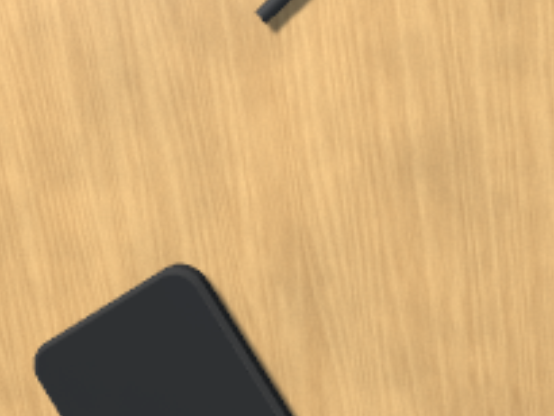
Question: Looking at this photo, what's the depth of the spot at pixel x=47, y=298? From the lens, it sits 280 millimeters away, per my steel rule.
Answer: 280 millimeters

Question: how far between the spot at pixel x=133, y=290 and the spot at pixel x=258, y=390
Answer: approximately 63 millimeters

